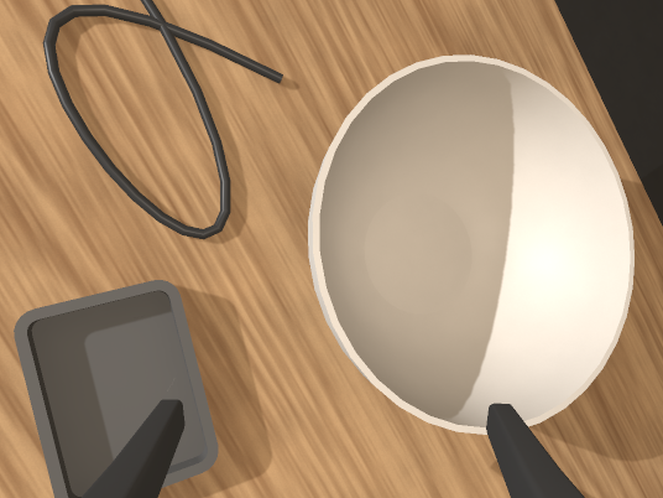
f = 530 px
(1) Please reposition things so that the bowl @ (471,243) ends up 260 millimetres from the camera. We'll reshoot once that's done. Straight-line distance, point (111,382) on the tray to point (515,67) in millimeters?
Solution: roughly 242 millimetres
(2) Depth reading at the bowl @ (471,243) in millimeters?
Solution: roughly 319 millimetres
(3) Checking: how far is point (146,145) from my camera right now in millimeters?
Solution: roughly 264 millimetres
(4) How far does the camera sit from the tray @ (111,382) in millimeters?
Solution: roughly 245 millimetres
